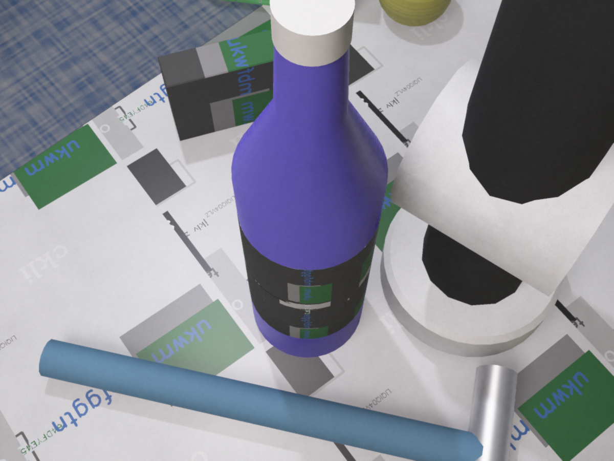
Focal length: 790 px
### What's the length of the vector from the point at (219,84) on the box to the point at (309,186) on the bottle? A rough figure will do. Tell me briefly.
They're about 24 cm apart.

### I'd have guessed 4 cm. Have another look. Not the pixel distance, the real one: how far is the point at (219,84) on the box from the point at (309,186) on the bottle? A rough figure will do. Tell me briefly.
It's about 24 cm.

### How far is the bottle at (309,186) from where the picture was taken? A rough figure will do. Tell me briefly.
Close to 34 cm.

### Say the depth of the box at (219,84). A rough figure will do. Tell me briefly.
Roughly 56 cm.

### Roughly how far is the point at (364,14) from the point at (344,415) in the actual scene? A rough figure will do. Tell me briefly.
About 34 cm.

